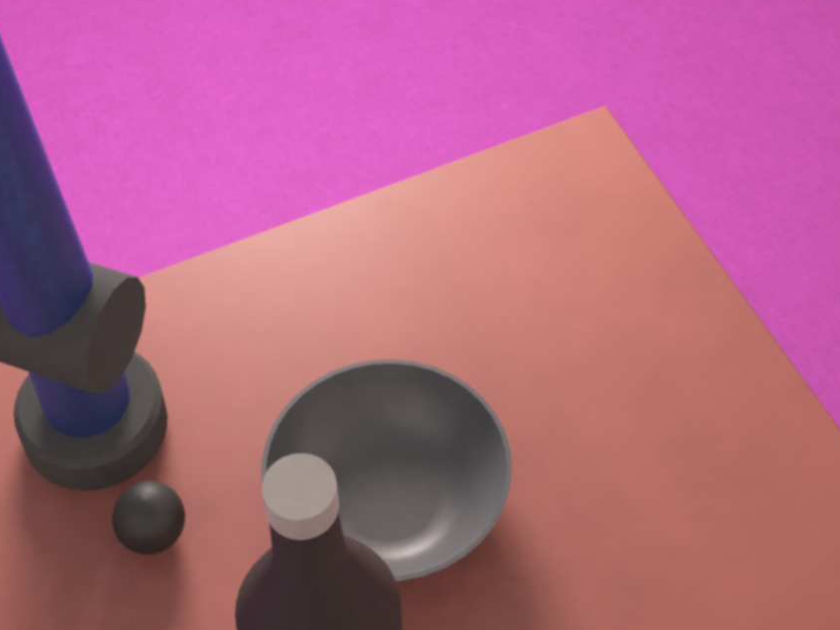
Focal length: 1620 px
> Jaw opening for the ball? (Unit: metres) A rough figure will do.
0.04
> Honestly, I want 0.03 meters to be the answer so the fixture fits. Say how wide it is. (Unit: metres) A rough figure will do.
0.04
